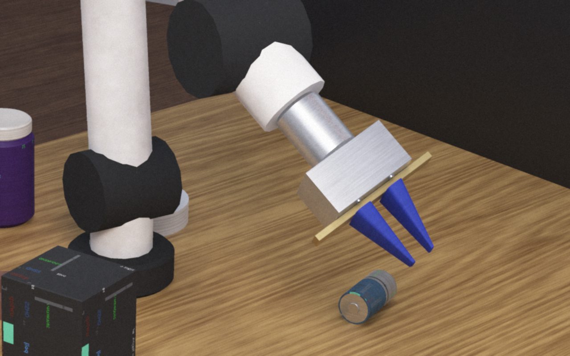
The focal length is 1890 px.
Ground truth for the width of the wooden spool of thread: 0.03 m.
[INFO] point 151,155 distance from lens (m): 1.81
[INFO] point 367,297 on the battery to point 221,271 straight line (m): 0.18
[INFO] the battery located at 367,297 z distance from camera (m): 1.78
